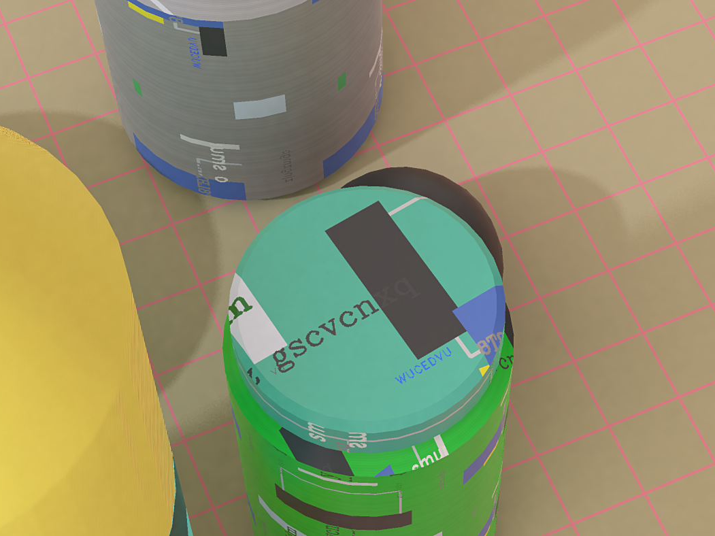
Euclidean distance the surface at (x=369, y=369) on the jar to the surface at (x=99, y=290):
118 millimetres.
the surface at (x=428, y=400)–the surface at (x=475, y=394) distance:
13 millimetres.
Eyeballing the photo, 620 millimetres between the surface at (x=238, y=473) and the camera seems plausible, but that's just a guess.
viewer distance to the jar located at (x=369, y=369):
460 millimetres.
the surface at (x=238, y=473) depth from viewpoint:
596 millimetres.
